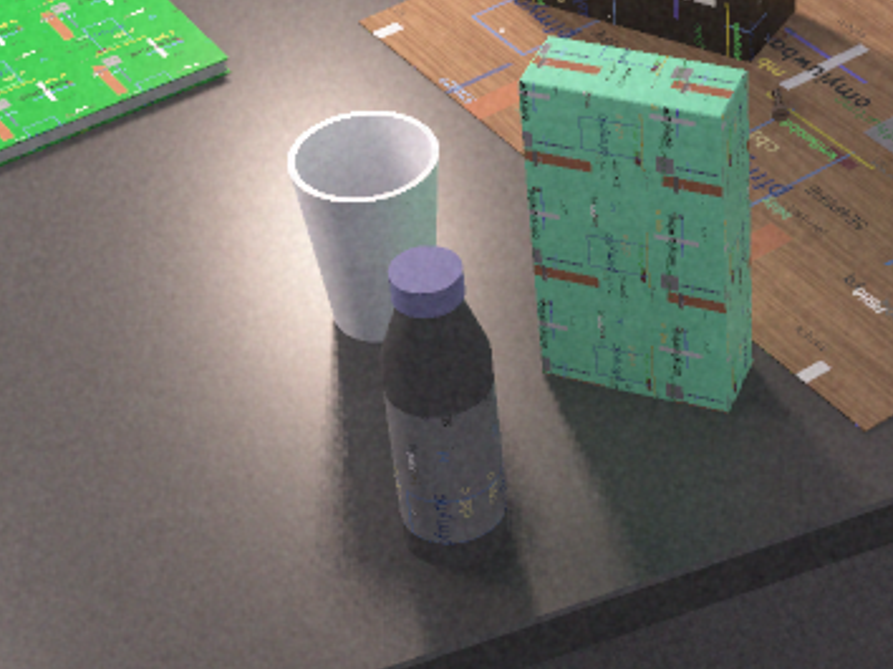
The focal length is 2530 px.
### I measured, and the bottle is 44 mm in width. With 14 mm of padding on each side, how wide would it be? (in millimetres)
72 mm

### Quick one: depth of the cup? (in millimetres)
1135 mm

